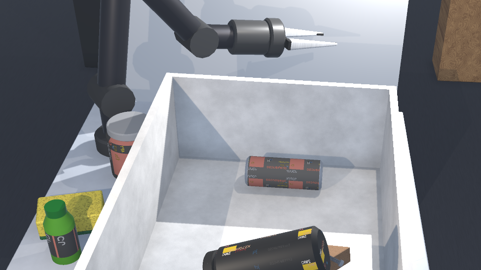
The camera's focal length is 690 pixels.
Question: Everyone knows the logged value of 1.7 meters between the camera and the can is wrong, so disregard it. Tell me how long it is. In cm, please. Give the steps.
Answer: Depth ≈ 118.3 cm
Edge pixels: (244, 170), (321, 175)
Apparent size = √((321 − 244)² + (175 − 170)²) = 77 px
Physical size = depth × apparent size ÷ focal length = 118.3 × 77 ÷ 690 = 13.2 cm
